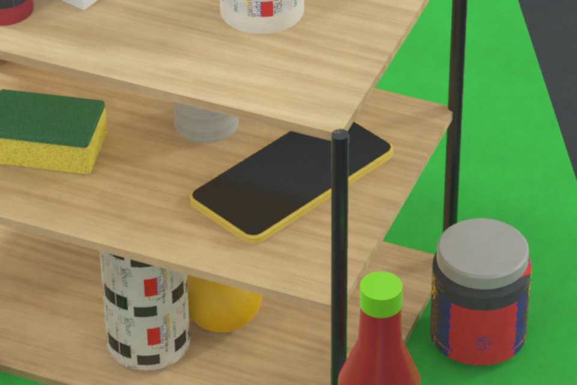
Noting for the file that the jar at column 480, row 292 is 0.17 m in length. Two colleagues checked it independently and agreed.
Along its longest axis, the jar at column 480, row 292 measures 0.17 m.
